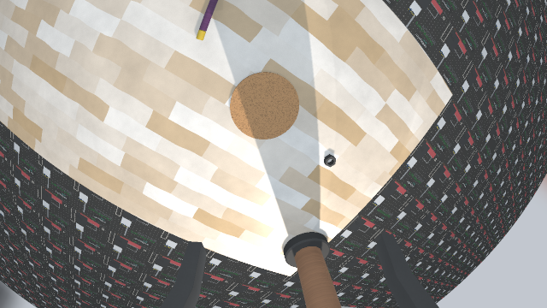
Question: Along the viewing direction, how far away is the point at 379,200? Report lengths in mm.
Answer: 1295 mm

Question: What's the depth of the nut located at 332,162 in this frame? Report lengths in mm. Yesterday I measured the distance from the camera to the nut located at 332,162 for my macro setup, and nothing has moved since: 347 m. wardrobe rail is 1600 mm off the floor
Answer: It looks closer to 347 mm, so I'd double-check that 347 m.

